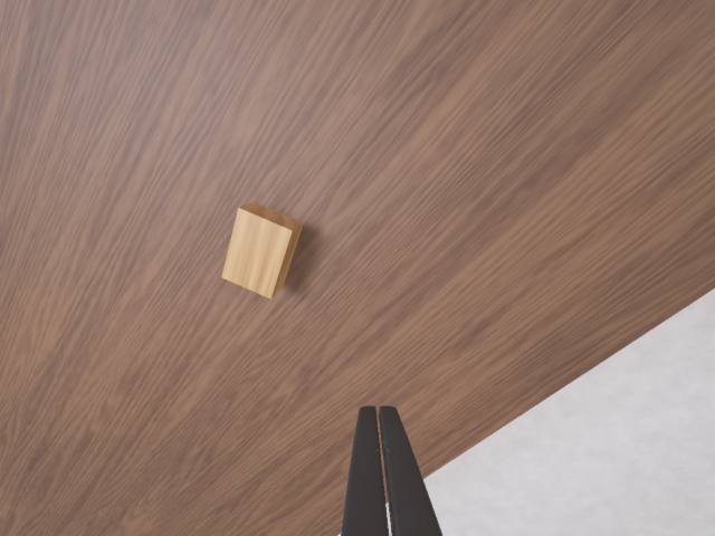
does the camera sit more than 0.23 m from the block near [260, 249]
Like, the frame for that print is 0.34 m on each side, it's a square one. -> Nope
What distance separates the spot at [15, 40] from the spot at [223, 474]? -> approx 0.324 m
